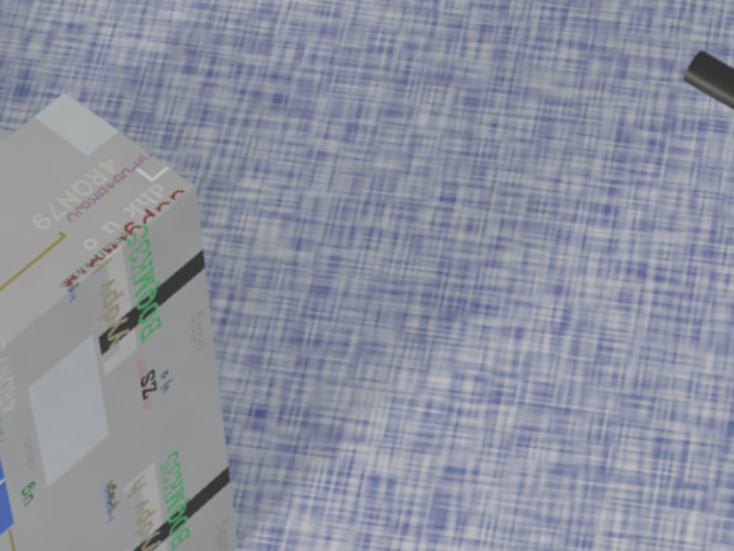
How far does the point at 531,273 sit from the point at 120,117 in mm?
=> 185
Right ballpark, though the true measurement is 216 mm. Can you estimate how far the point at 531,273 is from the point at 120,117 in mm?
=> 216
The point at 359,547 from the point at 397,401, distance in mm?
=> 78
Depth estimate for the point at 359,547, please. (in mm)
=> 1454
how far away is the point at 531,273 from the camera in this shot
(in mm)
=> 1542
